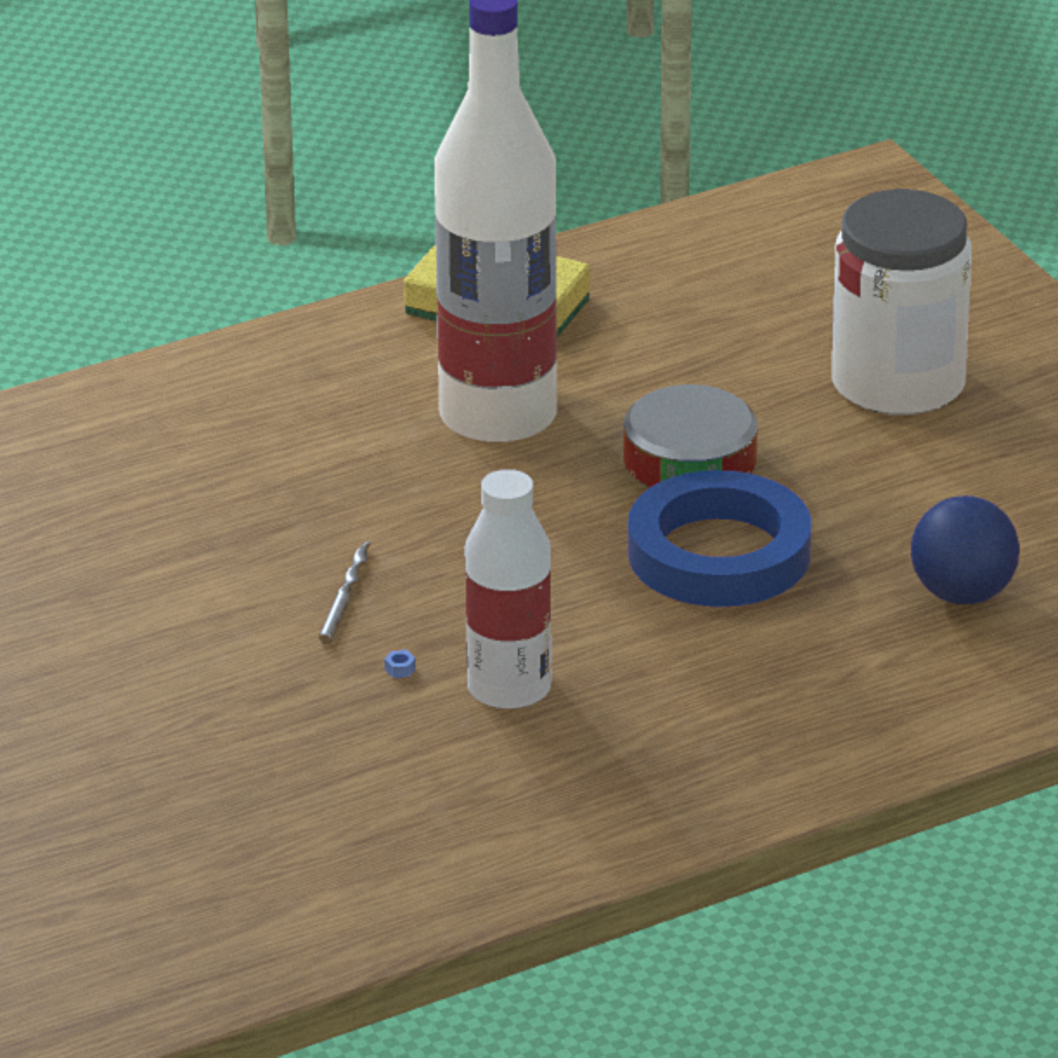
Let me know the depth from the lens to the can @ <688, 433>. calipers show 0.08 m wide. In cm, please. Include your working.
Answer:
Actual span ≈ 8.0 cm (from the question)
Edges: (624, 441), (755, 423)
Span in pixels = √((755 - 624)² + (441 - 423)²) = 132 px
Focal length ≈ 5160 px
Depth = focal length × actual span / span in pixels = 5160 × 8.0 / 132 = 312.7 cm
